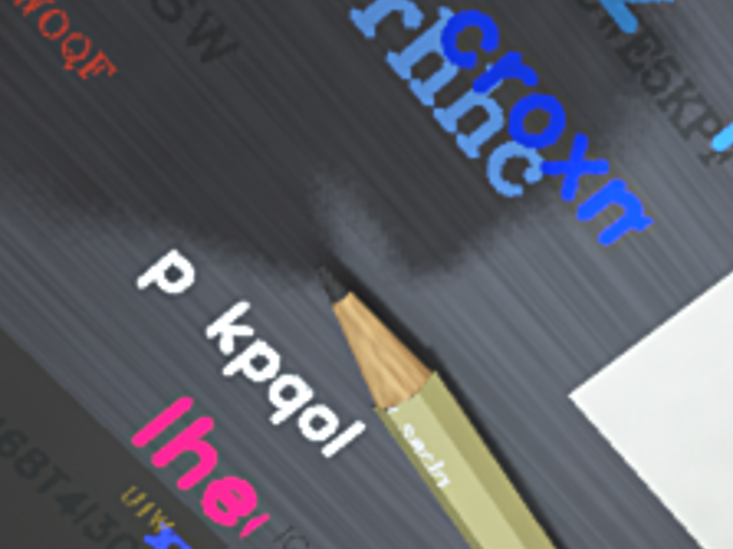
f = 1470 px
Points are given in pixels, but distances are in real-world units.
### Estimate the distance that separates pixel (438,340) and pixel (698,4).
58 mm.

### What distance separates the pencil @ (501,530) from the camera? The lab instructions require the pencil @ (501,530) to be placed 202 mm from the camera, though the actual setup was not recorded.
208 mm.

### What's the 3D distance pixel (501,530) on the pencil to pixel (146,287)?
60 mm.

